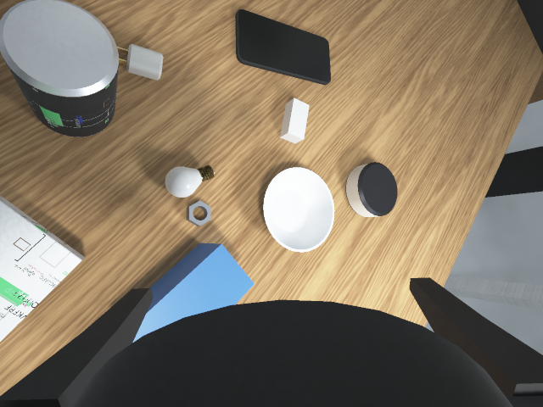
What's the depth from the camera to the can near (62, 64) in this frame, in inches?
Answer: It's roughly 8.7 in from the lens.
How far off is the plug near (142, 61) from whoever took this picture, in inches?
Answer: Around 13.2 in.
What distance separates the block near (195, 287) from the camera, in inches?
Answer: It's 11.1 in away.
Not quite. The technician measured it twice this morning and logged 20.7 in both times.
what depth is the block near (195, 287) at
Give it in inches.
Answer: The camera is 20.7 in from the block near (195, 287).
